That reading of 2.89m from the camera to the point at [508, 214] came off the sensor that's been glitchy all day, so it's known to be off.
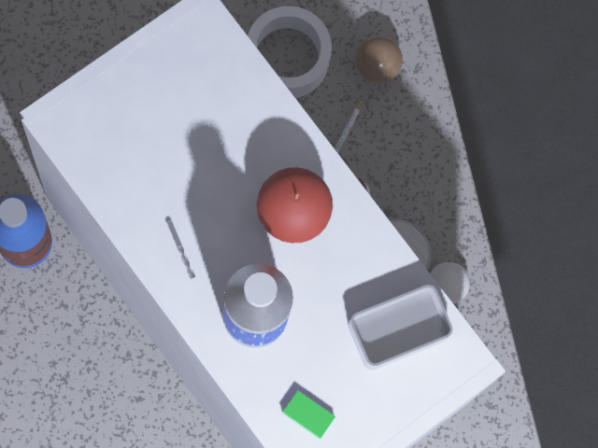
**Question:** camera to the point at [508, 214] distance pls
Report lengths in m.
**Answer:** Around 3.24m

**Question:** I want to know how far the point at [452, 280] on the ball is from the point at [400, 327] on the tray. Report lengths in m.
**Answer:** Around 0.34m

